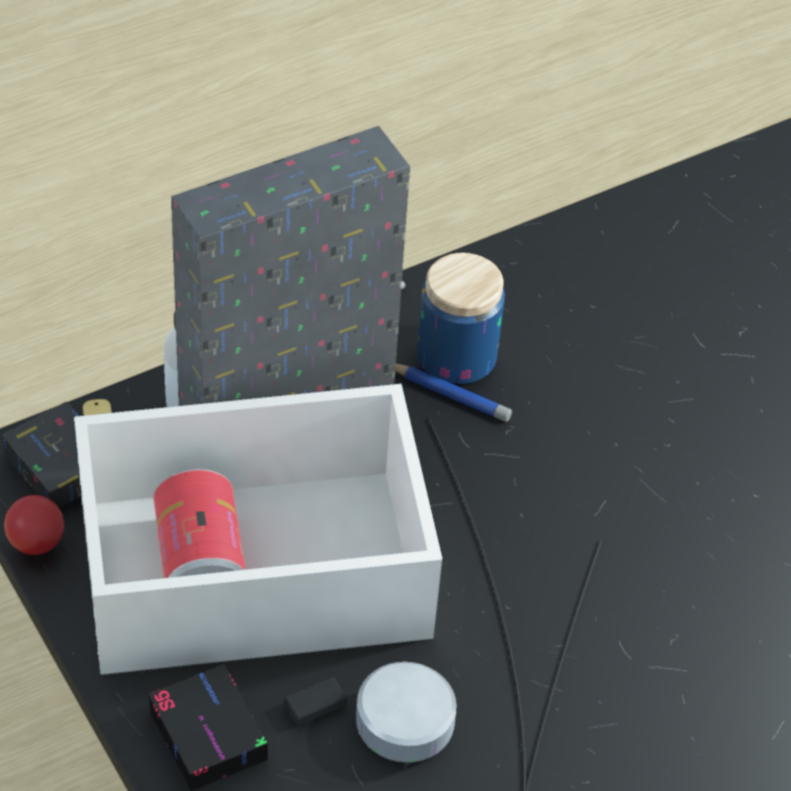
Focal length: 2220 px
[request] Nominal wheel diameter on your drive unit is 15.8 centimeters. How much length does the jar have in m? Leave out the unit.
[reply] 0.13
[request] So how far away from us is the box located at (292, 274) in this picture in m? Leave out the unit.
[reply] 1.96
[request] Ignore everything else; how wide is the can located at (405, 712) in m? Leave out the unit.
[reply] 0.08
